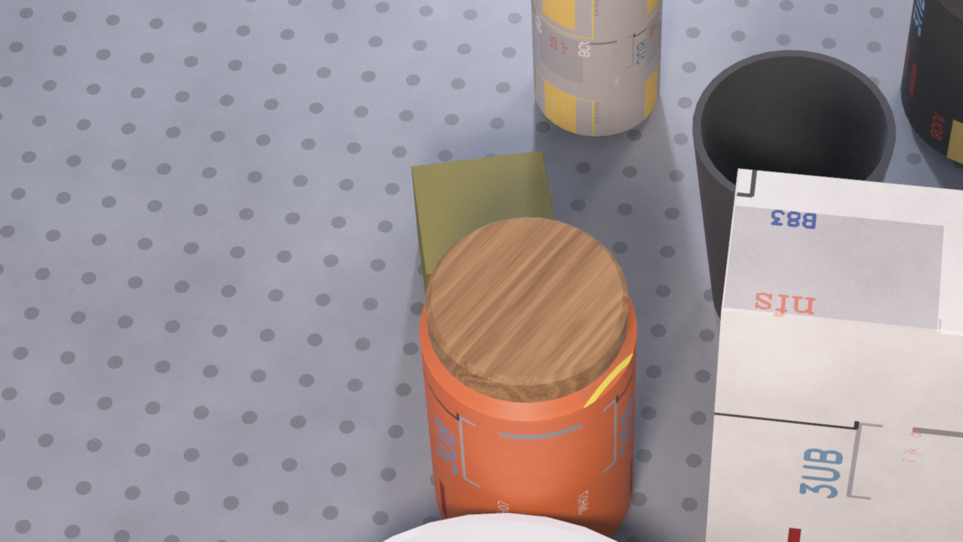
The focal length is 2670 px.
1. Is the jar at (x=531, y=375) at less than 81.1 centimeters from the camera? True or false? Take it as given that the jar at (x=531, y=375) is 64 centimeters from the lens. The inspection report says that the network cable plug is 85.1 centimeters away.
true
